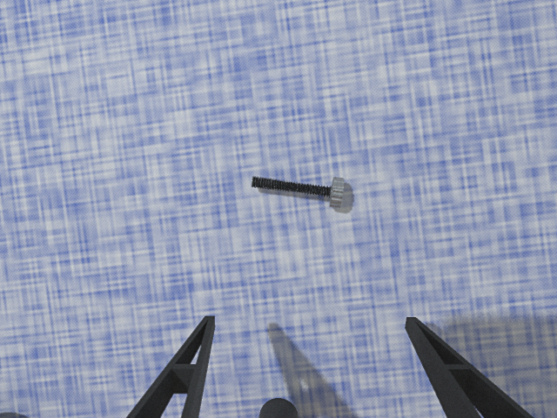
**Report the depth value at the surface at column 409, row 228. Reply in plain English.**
Relative to the camera, the surface at column 409, row 228 sits at a depth of 159 mm.

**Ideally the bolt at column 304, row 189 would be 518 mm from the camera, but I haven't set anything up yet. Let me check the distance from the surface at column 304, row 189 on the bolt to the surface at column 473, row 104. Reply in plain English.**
The vector from the surface at column 304, row 189 on the bolt to the surface at column 473, row 104 has a length of 75 mm.

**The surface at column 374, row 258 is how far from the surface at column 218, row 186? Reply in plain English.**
The 3D distance between the surface at column 218, row 186 and the surface at column 374, row 258 comes to 70 mm.

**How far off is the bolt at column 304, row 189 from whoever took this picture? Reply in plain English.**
The distance from the camera to the bolt at column 304, row 189 is 154 mm.

